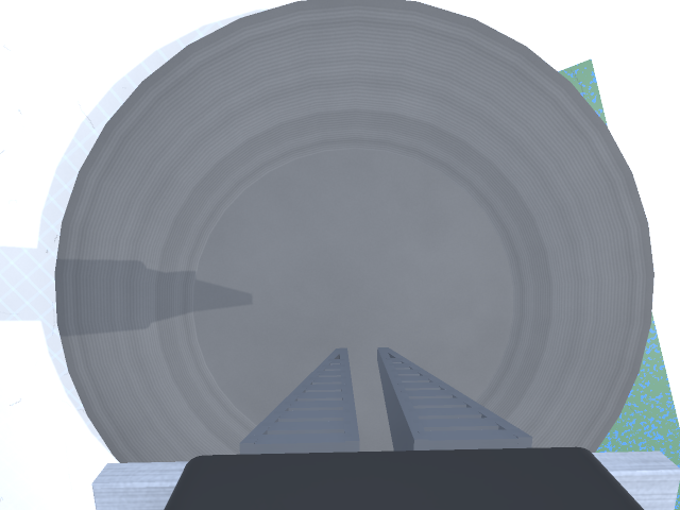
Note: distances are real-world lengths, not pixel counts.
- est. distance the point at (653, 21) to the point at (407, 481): 0.213 m
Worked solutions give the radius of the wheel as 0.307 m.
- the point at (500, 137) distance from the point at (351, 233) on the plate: 0.076 m
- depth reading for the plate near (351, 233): 0.184 m
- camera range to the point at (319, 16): 0.155 m
